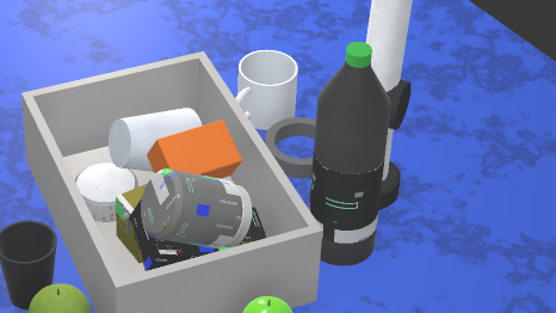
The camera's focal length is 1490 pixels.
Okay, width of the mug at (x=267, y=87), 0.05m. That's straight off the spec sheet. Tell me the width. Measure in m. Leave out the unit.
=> 0.05
